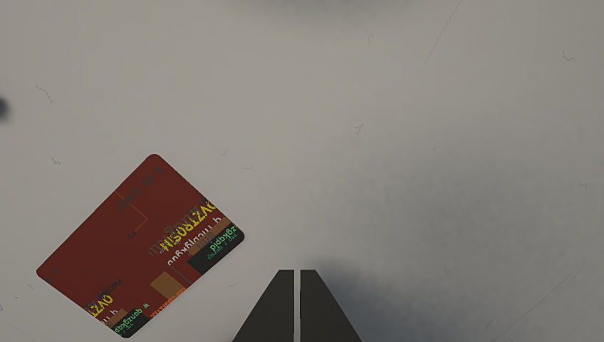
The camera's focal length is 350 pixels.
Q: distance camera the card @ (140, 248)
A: 156 mm.
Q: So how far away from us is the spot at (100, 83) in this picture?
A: 133 mm.
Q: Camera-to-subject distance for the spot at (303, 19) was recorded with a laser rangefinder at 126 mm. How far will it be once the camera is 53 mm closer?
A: 73 mm.
